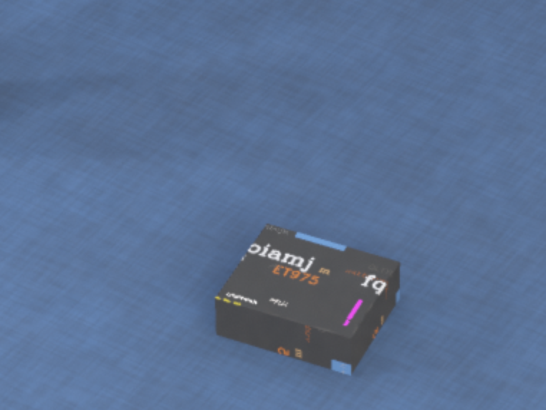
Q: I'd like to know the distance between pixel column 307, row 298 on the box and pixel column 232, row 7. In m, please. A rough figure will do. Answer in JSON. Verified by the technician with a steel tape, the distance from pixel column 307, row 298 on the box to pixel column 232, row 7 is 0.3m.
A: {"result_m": 0.3}
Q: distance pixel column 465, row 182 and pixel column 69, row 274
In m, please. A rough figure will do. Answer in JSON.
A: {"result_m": 0.2}
